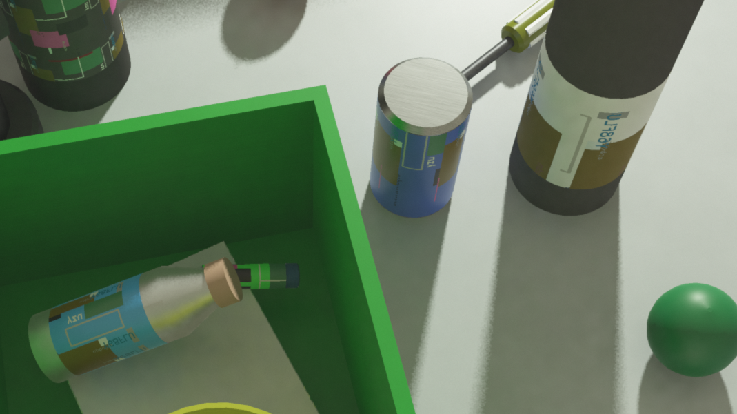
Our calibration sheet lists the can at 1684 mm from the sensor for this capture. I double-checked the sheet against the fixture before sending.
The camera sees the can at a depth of 1684 mm.
